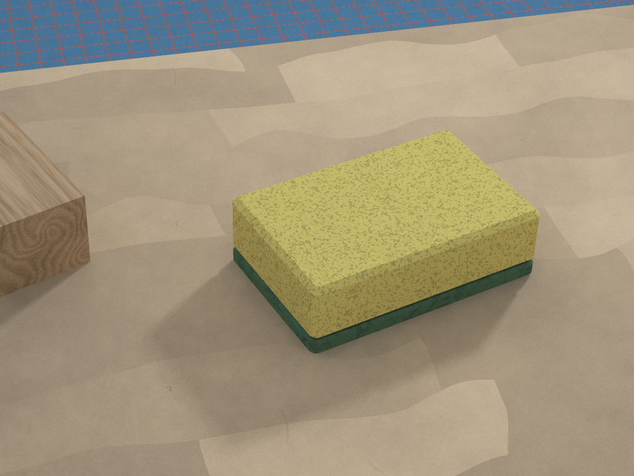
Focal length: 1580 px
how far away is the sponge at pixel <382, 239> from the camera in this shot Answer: 530 millimeters
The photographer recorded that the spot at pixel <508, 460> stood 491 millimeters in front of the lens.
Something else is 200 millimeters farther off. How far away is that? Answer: 691 millimeters
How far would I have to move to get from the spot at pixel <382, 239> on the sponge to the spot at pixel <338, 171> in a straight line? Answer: 41 millimeters
